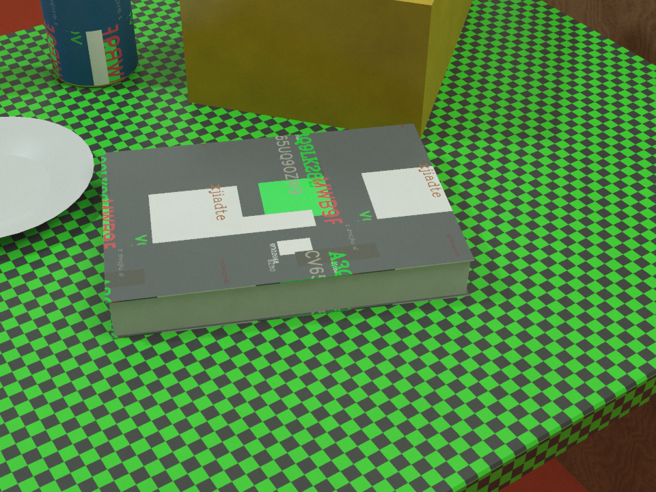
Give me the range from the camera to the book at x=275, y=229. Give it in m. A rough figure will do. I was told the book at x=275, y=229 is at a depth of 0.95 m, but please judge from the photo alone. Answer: 0.68 m
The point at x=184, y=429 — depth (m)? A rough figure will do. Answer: 0.59 m
